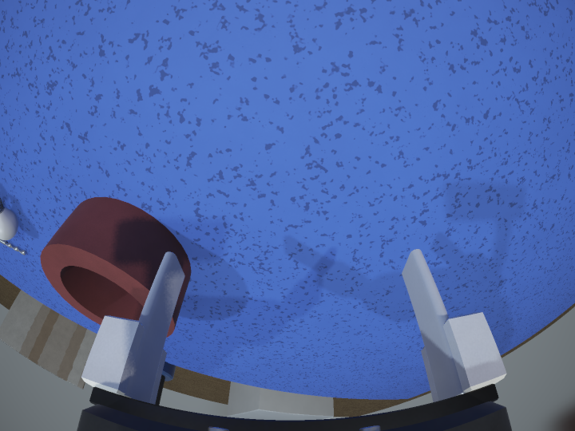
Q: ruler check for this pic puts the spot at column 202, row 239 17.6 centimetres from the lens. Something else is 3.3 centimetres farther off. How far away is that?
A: 20.9 centimetres
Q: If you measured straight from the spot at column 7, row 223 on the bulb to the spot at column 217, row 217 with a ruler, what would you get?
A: 21.8 centimetres
